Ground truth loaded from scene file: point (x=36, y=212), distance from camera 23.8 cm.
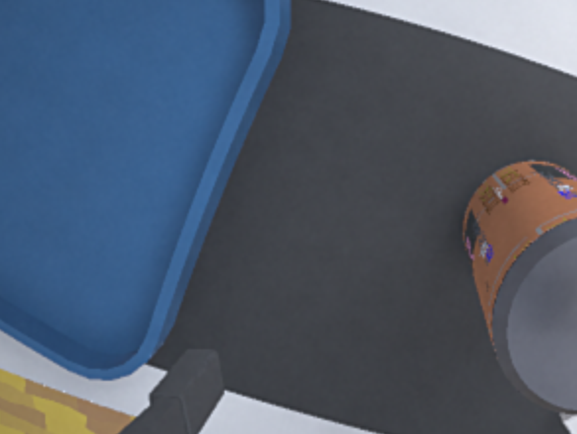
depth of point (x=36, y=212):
23.8 cm
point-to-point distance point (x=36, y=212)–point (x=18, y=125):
3.7 cm
